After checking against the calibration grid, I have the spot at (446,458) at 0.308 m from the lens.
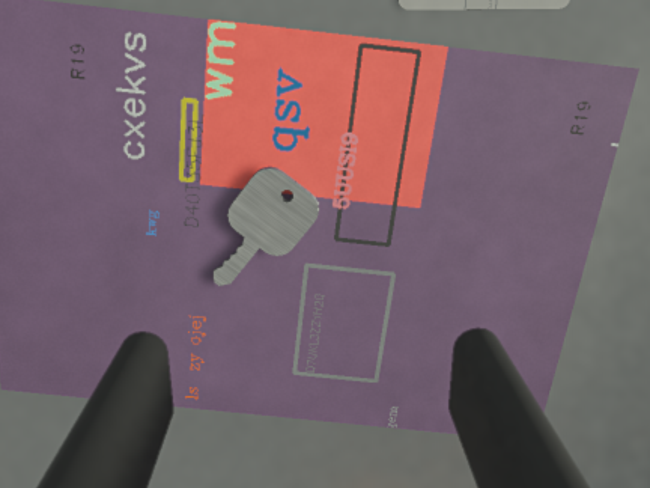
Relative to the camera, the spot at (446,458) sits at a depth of 0.308 m.
